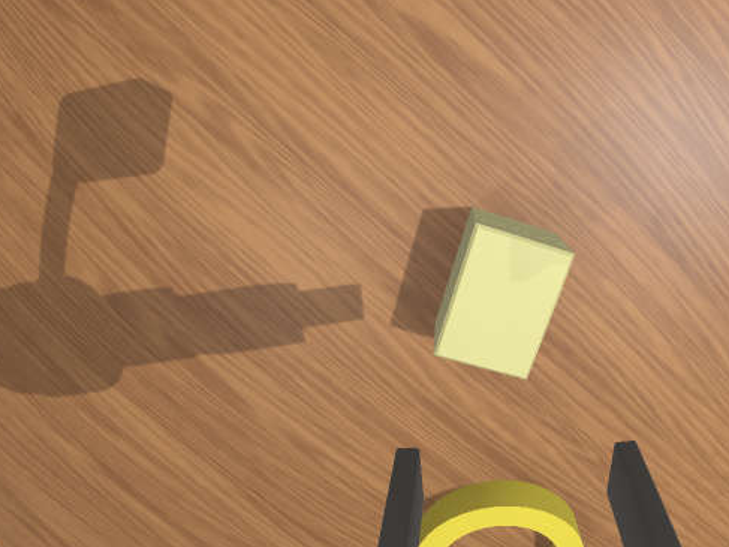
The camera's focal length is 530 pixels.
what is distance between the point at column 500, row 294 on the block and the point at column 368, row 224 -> It comes to 7.7 cm.
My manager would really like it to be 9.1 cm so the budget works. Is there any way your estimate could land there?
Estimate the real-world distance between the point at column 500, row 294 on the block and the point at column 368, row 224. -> Close to 7.7 cm.
